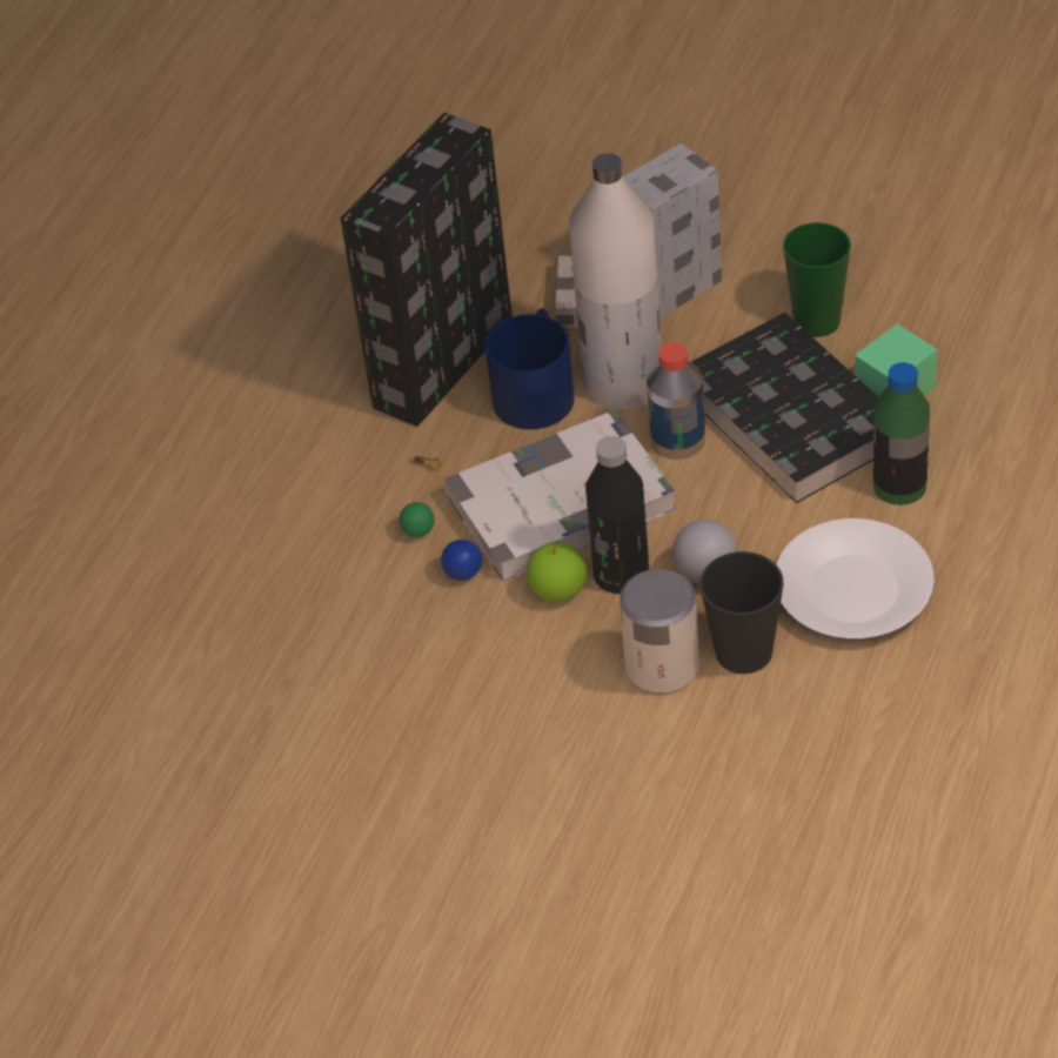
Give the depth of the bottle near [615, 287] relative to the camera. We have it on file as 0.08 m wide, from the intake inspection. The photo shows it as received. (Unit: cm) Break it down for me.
True size ≈ 8.0 cm (your figure)
Endpoints: (574, 284), (656, 277)
Size in the image = √((656 - 574)² + (284 - 277)²) = 82 px
Focal length ≈ 2820 px
Depth = focal length × true size / size in the image = 2820 × 8.0 / 82 = 275.1 cm
